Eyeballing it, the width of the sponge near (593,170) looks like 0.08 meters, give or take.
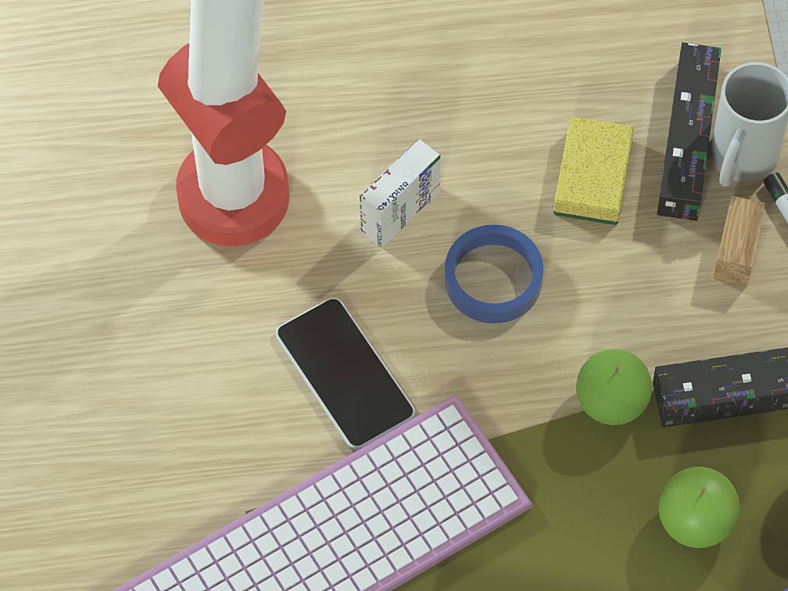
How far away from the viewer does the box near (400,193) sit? around 2.59 meters
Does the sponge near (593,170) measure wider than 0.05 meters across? yes
